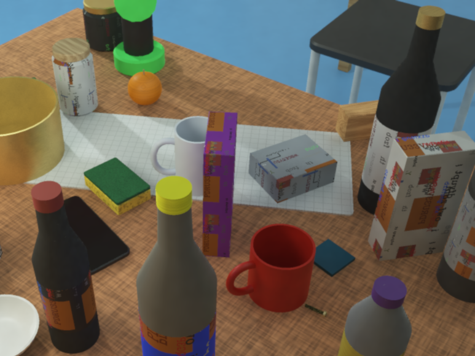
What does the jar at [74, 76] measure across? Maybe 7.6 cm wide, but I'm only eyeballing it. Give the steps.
Depth ≈ 109.0 cm
Edge pixels: (55, 80), (94, 73)
Apparent size = √((94 - 55)² + (80 - 73)²) = 40 px
Focal length ≈ 640 px
Actual size = depth × apparent size / focal length = 109.0 × 40 / 640 = 6.8 cm
